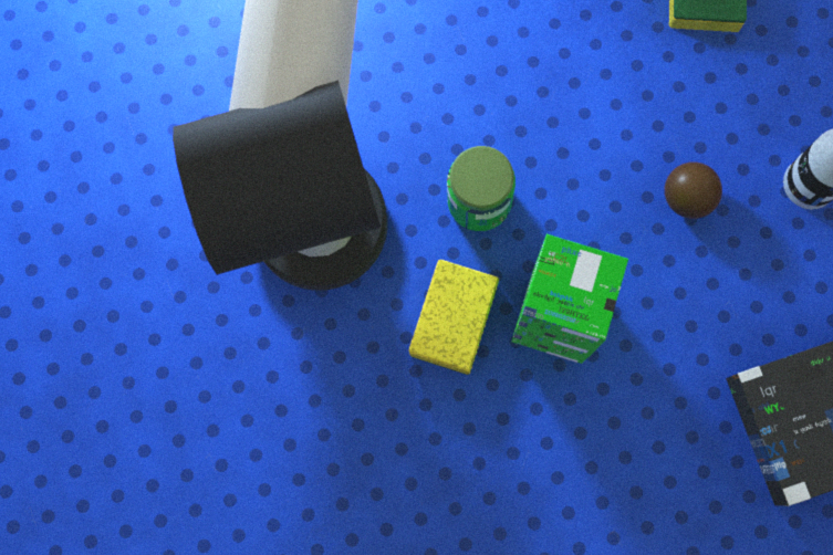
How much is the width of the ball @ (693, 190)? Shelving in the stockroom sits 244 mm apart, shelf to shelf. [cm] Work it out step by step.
Depth ≈ 120.3 cm
Opposite edges: (673, 210), (713, 170)
Size in pixels = √((713 - 673)² + (210 - 170)²) = 57 px
Focal length ≈ 1230 px
Physical size = depth × size in pixels / focal length = 120.3 × 57 / 1230 = 5.6 cm
